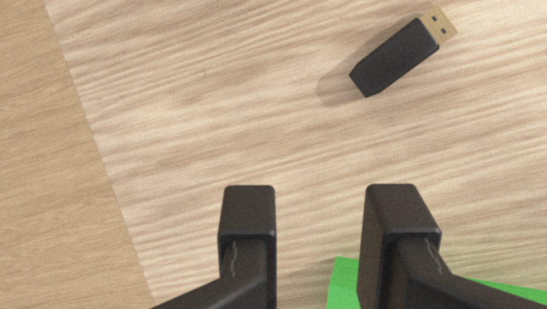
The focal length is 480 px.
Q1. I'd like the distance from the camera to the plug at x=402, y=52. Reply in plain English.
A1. Its depth is about 8 inches.

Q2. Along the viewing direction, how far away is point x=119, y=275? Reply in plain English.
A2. Depth: 52 inches.

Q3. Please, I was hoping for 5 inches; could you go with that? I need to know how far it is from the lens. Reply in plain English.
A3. The depth is 52 inches.

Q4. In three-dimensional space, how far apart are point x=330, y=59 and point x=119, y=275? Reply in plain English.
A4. Around 49 inches.

